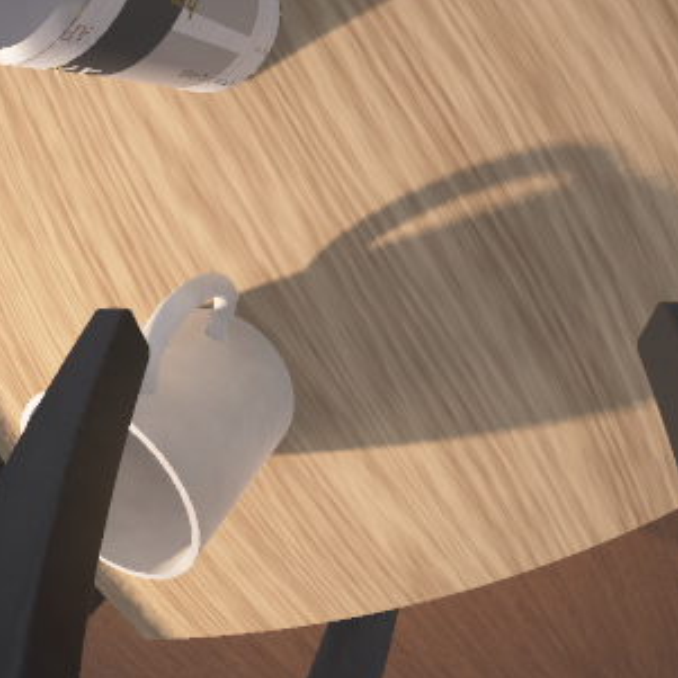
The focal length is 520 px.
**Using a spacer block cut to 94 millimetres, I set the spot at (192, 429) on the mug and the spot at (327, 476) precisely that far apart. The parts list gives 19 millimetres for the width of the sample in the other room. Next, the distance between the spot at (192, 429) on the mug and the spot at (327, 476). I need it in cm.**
9.4

